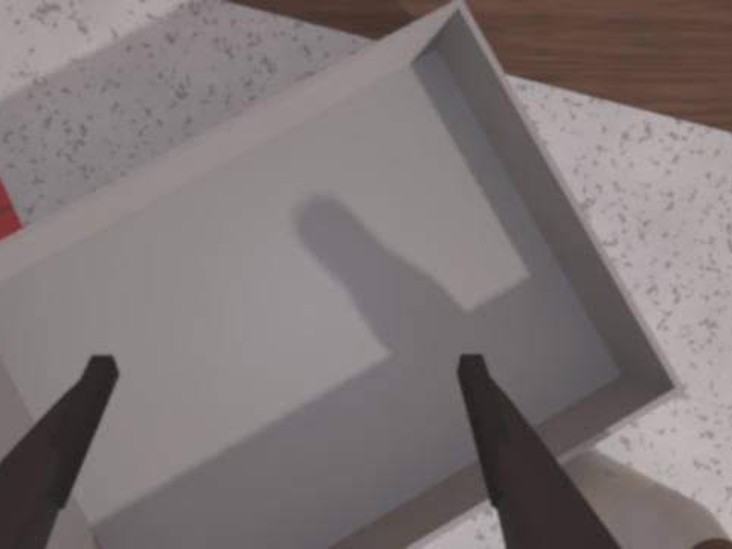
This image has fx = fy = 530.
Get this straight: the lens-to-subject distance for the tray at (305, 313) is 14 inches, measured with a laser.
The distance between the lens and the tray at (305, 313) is 14 inches.
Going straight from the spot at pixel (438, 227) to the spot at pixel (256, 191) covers 5 inches.
